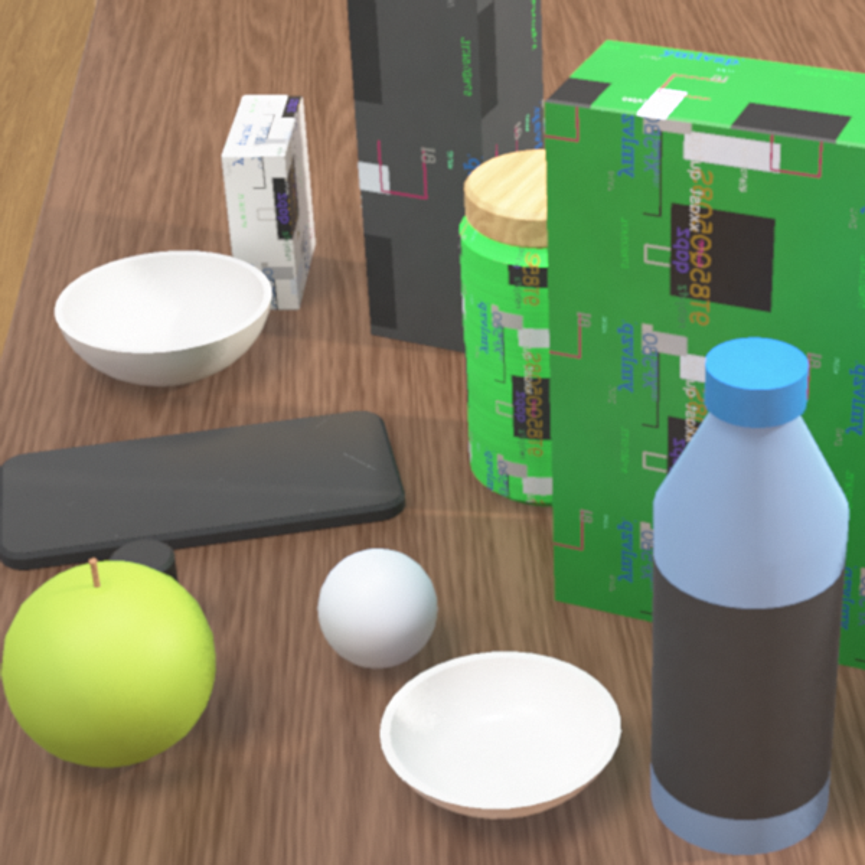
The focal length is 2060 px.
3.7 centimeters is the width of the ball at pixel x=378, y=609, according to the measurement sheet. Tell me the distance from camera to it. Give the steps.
Actual span = 3.7 cm (as stated)
Edges: (319, 608), (436, 608)
Span in the image = 436 − 319 = 117 px
Depth = focal length × actual span ÷ span in the image = 2060 × 3.7 ÷ 117 = 65.1 cm
